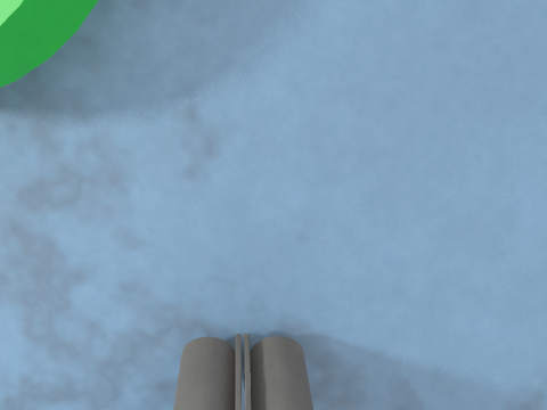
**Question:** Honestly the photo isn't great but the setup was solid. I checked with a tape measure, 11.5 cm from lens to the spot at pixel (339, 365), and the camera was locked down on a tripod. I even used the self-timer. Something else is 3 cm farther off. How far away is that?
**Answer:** That would be 14.5 cm.

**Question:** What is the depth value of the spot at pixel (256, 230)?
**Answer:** Depth: 10.8 cm.

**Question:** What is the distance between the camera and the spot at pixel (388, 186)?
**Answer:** It's 10.6 cm away.

